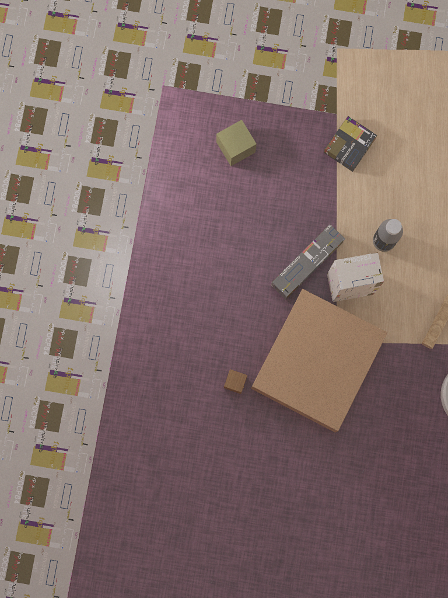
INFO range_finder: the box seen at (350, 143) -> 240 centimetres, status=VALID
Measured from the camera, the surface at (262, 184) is 242 centimetres away.
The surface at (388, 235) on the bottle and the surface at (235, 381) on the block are 43 centimetres apart.
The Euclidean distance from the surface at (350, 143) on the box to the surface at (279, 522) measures 80 centimetres.
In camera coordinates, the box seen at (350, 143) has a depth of 240 centimetres.
